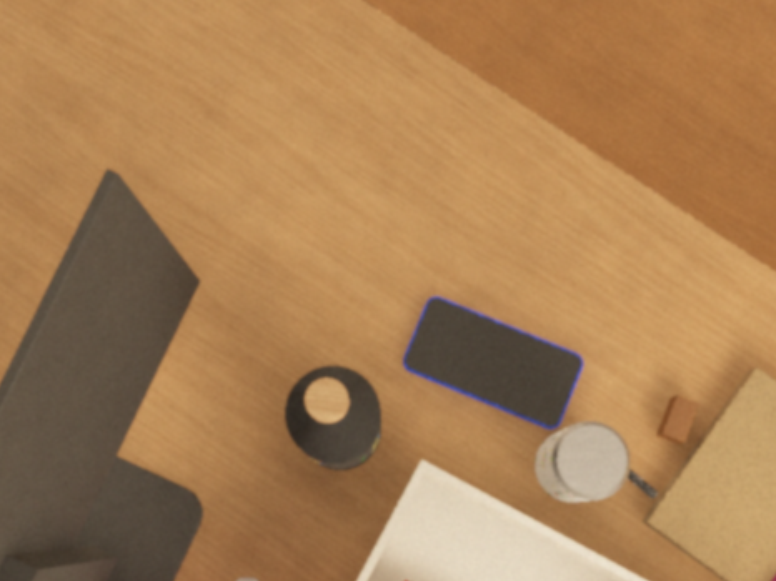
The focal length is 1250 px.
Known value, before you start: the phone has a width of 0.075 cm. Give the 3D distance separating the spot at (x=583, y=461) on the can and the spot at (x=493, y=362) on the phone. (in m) approximately 0.163 m
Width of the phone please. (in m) 0.075 cm can't be right. It looks like about 0.075 m.
